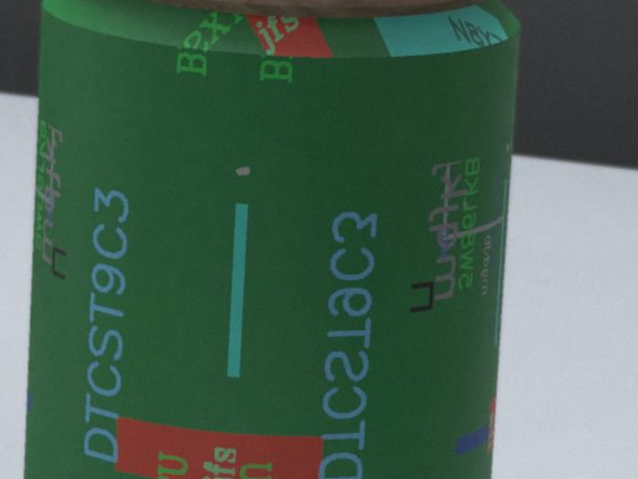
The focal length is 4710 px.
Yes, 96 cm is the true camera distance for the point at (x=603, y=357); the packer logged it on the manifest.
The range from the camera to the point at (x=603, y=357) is 96 cm.
